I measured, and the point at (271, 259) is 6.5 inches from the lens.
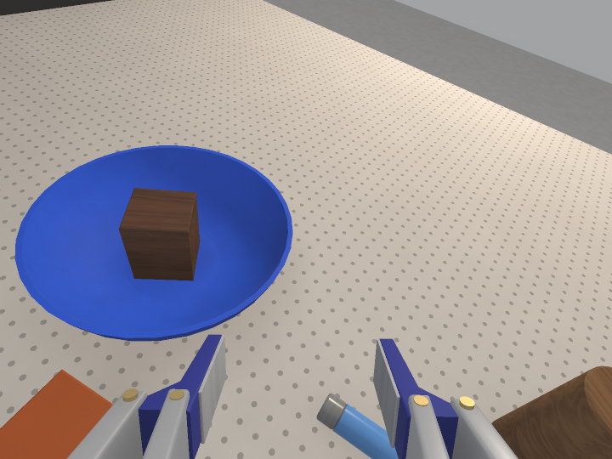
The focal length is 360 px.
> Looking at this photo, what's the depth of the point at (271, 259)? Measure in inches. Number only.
6.5
